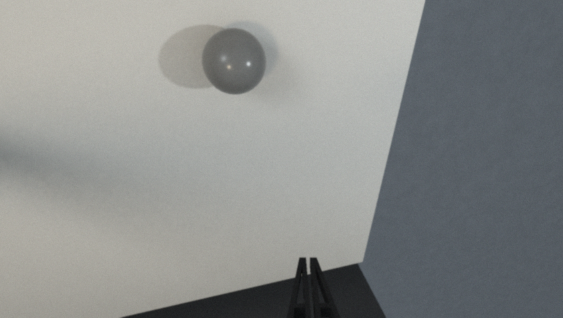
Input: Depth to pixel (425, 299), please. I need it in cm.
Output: Approx. 244 cm
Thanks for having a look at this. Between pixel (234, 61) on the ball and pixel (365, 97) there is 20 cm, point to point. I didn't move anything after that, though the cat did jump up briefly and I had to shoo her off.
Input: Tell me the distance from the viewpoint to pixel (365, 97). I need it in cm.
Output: Approx. 42 cm
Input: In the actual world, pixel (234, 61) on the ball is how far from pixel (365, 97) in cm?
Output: 20 cm
